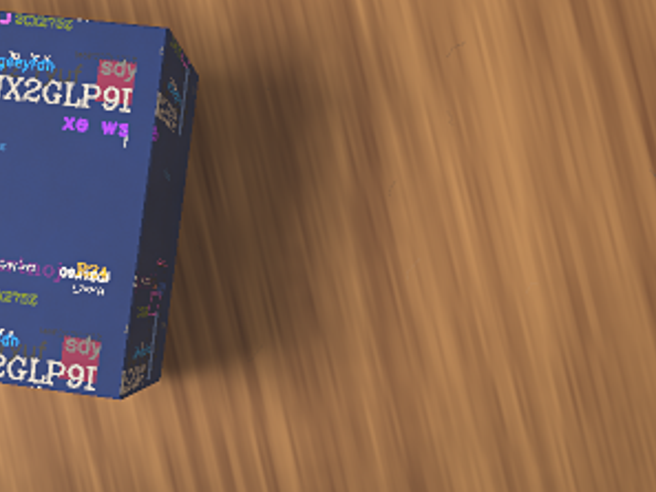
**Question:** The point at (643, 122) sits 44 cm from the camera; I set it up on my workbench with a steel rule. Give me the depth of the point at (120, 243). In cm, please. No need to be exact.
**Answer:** Around 36 cm

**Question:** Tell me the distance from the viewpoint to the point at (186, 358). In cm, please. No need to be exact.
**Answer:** Around 44 cm

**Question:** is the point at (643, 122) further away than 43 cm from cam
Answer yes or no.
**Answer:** Yes

